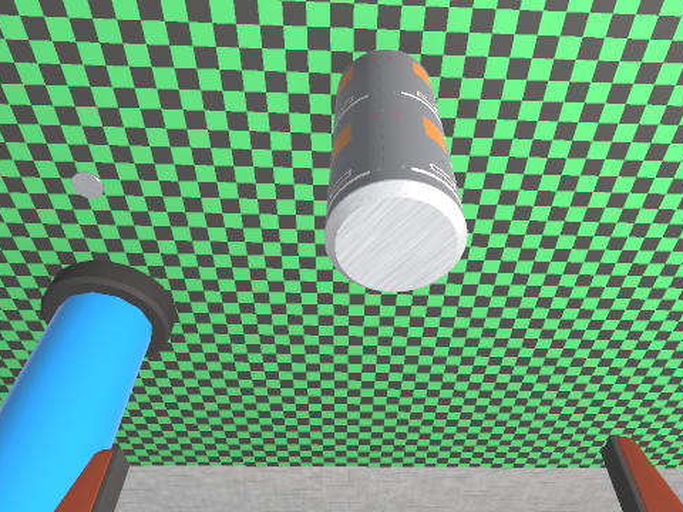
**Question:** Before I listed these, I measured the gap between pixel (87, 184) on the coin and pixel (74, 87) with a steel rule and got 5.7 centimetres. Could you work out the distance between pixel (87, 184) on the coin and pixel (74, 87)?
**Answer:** 5.7 centimetres

